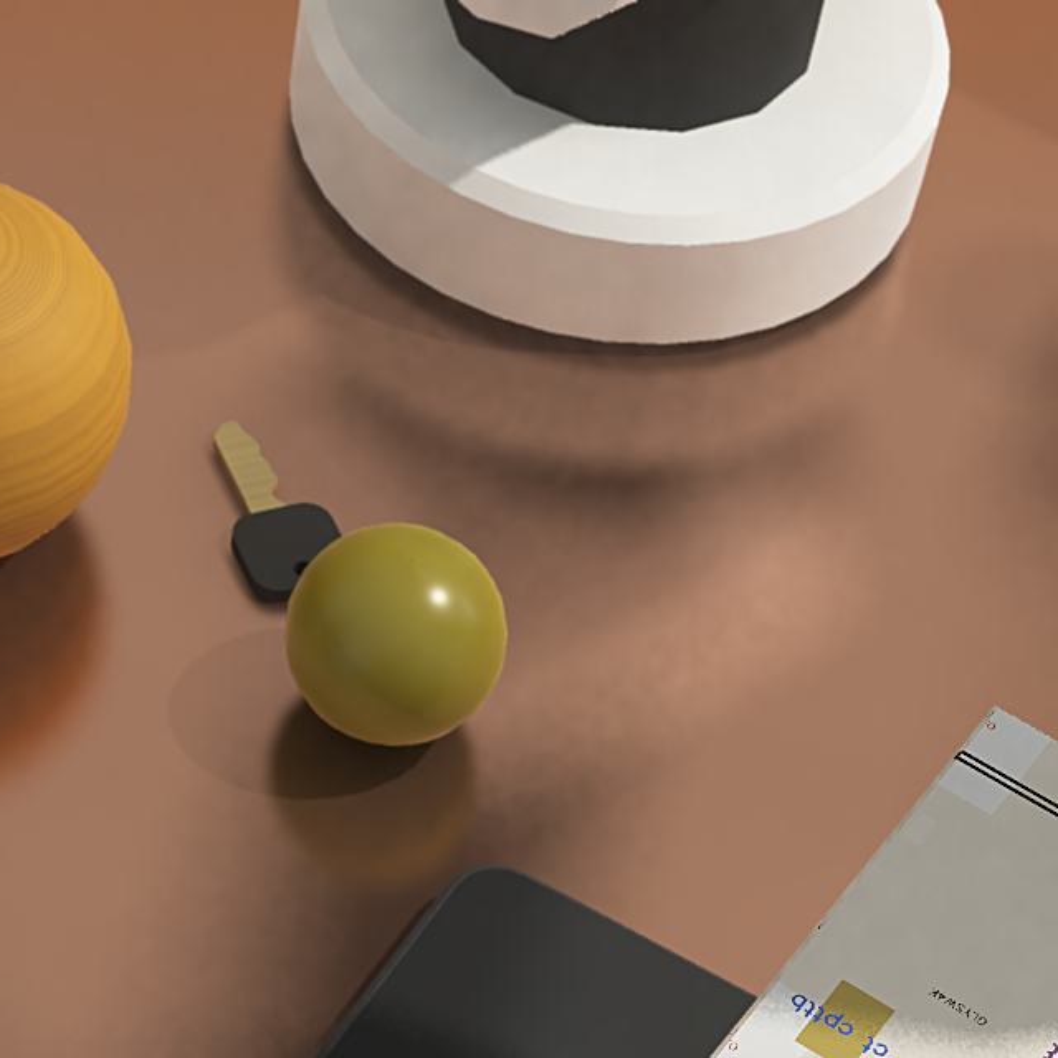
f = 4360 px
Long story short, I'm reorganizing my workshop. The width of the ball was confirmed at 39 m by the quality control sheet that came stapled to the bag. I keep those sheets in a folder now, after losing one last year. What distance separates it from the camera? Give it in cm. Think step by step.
39 m can't be right, so I'll go by the picture.
Real size ≈ 3.9 cm
Edge pixels: (285, 633), (506, 633)
Size in the image = 506 - 285 = 221 px
Depth = focal length × real size / size in the image = 4360 × 3.9 / 221 = 76.9 cm
